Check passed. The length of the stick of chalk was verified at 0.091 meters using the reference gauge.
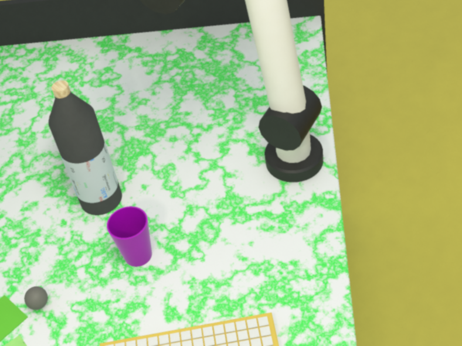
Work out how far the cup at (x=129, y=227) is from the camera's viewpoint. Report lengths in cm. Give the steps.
Actual size ≈ 11.3 cm
Edges: (125, 206), (132, 265)
Apparent size = √((132 − 125)² + (265 − 206)²) = 59 px
Focal length ≈ 770 px
Distance from the camera = focal length × actual size ÷ apparent size = 770 × 11.3 ÷ 59 = 147.5 cm
